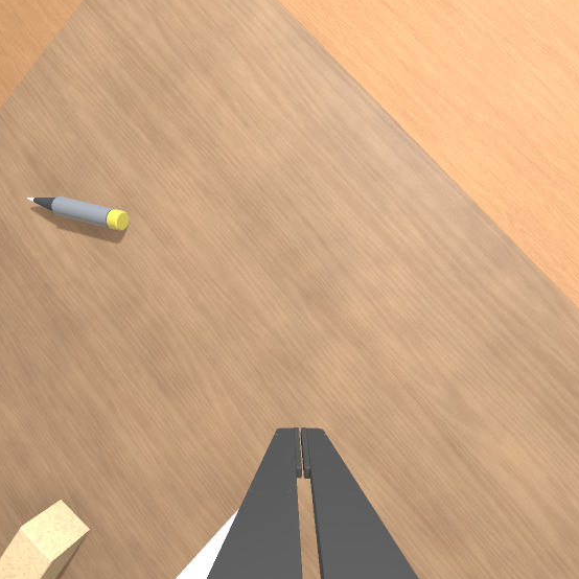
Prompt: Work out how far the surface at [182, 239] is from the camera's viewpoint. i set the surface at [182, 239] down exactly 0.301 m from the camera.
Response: 0.301 m

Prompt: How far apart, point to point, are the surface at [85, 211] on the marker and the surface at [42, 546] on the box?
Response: ~0.257 m

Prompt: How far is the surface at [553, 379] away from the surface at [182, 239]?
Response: ~0.269 m

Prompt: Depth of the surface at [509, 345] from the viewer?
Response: ~0.247 m

